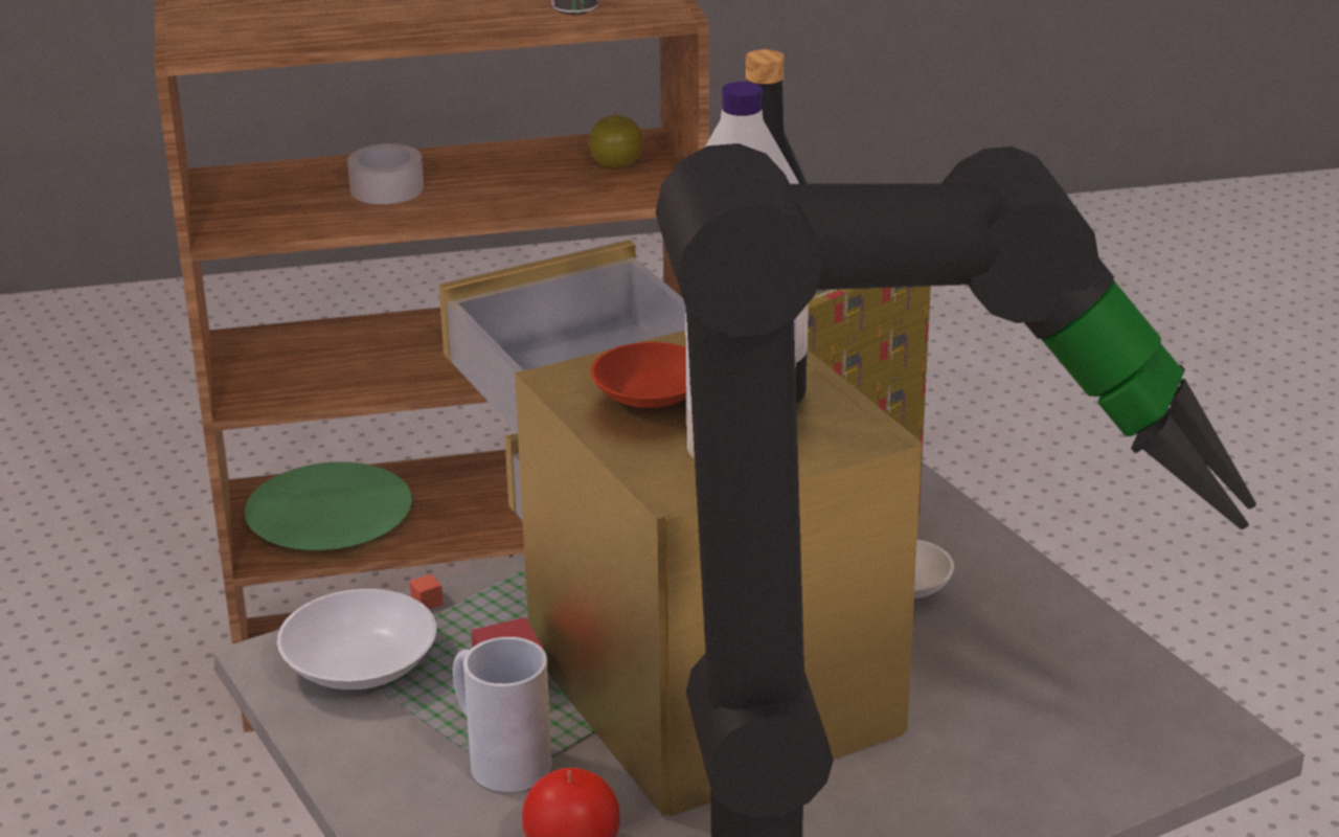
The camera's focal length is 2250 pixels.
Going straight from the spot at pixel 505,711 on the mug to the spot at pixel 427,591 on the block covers 1 foot.
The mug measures 0.2 feet across.
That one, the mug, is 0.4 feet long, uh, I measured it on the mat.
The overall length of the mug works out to 0.4 feet.
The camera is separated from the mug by 5.8 feet.
